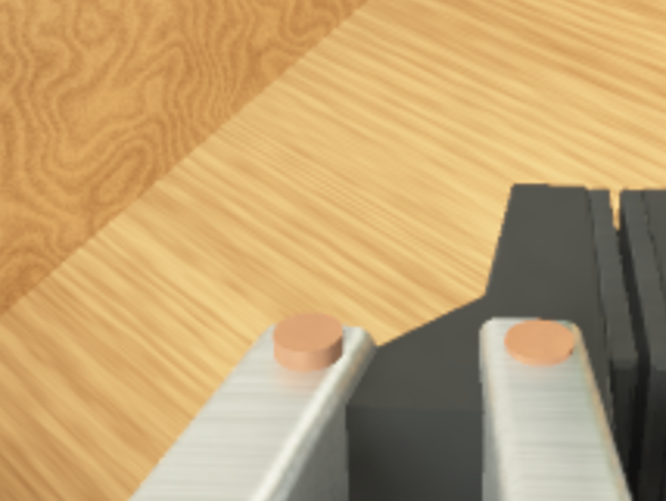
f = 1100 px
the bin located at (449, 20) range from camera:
252 mm
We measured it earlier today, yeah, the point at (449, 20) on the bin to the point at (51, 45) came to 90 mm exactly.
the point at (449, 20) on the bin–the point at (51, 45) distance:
90 mm
